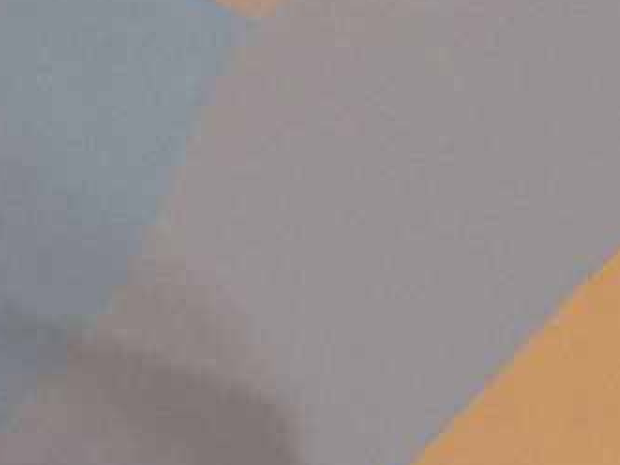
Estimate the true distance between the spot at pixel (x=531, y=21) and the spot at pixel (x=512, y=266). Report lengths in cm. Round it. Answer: 4
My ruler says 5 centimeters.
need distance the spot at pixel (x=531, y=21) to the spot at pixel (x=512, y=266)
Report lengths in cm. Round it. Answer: 5
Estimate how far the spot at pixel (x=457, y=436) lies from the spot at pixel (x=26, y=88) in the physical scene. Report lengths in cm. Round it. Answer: 10
